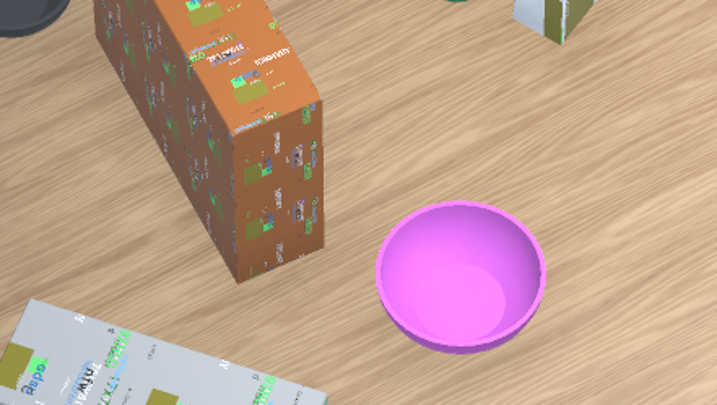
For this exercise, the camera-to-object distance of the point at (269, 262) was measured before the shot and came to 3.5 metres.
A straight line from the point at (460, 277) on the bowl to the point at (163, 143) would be 0.2 metres long.
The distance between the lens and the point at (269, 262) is 3.5 metres.
